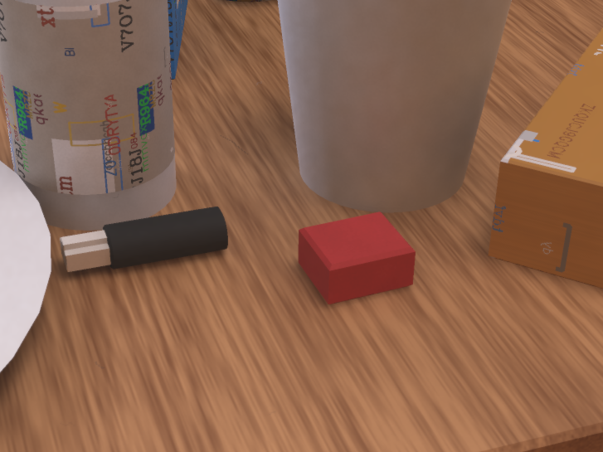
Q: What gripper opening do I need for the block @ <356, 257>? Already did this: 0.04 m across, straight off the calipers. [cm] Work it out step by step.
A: Real size ~ 4.0 cm (your figure)
There's nothing to calculate: the width is 4.0 cm.
